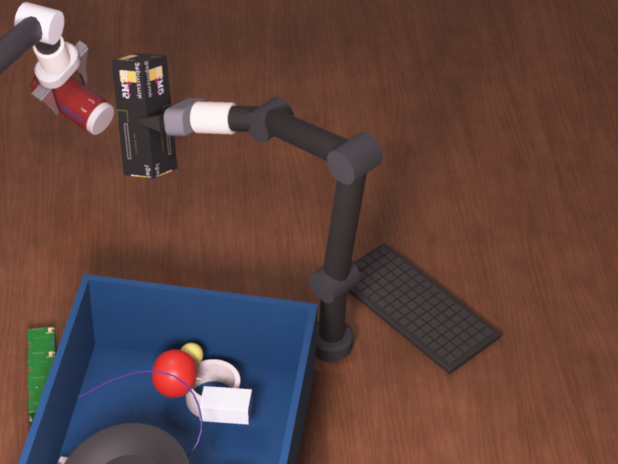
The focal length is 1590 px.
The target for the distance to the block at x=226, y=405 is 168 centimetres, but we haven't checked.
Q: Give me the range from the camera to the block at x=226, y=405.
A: I'd estimate 261 centimetres.
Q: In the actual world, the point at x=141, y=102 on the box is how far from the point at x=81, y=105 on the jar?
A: Looks like 17 centimetres.
